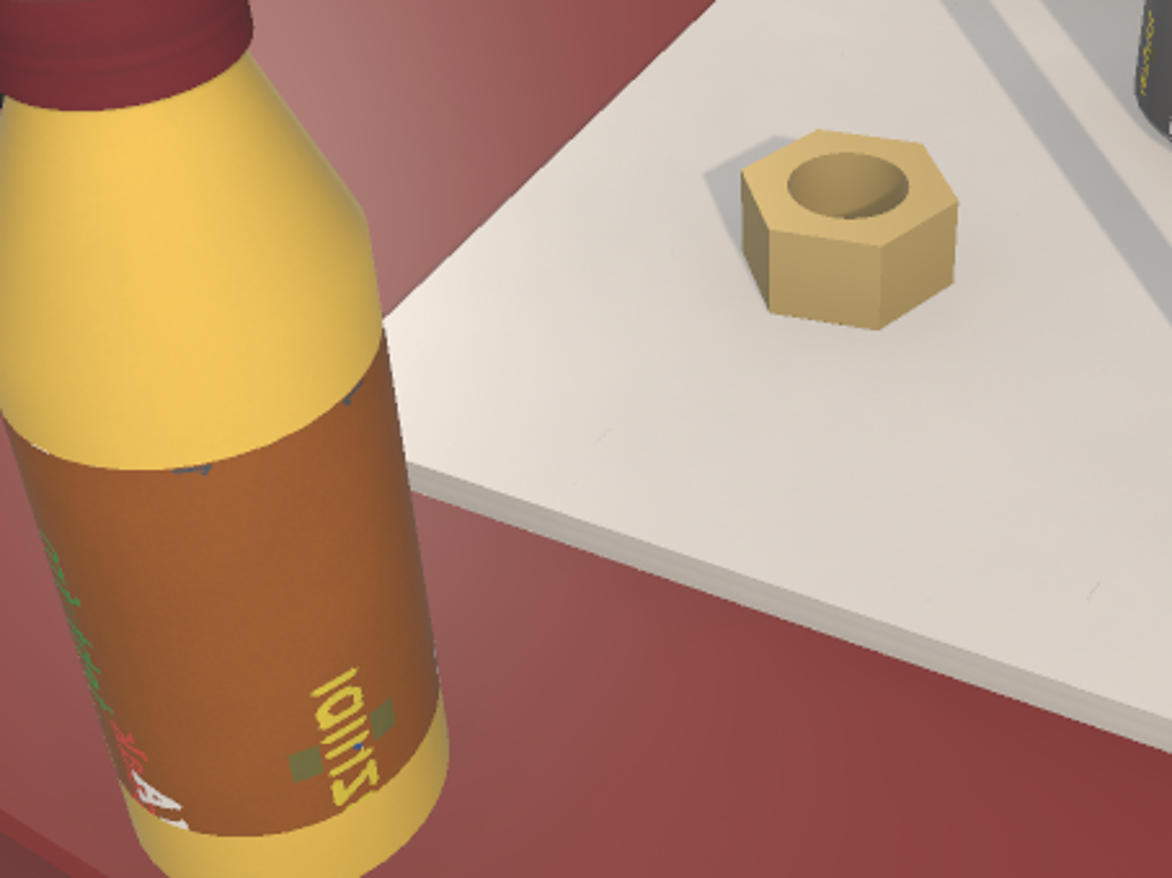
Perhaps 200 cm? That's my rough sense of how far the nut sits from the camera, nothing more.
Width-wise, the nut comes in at 4.3 cm.
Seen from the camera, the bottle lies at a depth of 21.2 cm.
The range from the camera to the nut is 35 cm.
